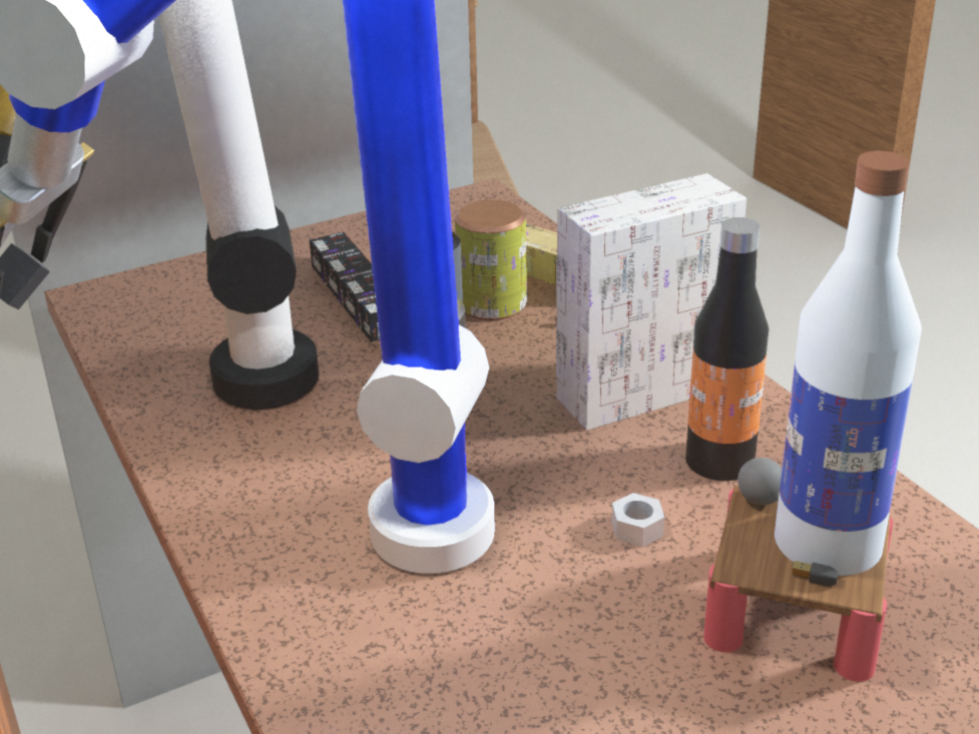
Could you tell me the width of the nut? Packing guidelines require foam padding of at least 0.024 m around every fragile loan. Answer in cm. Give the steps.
Distance ≈ 102.2 cm
Opposite edges: (612, 520), (663, 520)
Size in the image = 663 - 612 = 51 px
Focal length ≈ 1270 px
True size = distance * size in the image / focal length = 102.2 * 51 / 1270 = 4.1 cm
